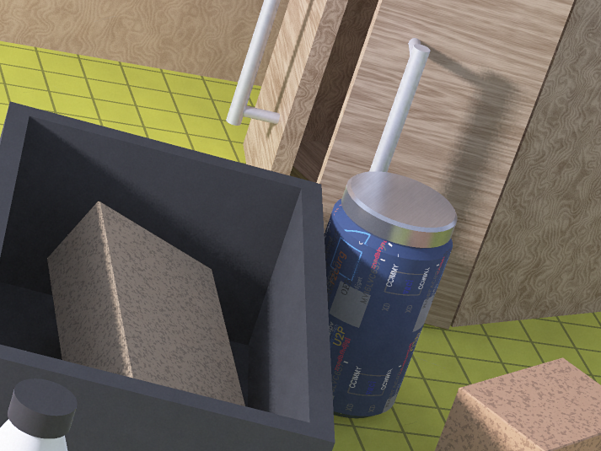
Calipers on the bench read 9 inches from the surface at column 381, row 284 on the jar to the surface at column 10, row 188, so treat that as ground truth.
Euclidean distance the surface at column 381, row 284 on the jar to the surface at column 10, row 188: 9 inches
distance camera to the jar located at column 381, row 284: 55 inches
